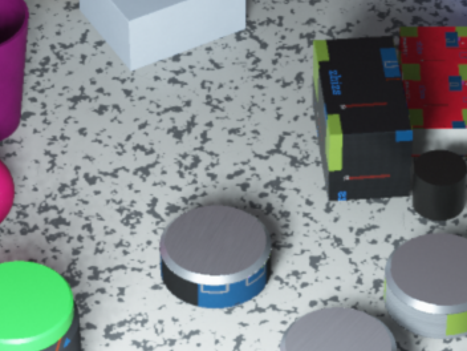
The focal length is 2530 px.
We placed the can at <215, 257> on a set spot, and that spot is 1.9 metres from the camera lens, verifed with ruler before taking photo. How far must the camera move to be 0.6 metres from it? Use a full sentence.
That would be 1.3 metres.

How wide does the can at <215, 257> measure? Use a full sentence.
The width across the can at <215, 257> works out to 0.08 metres.

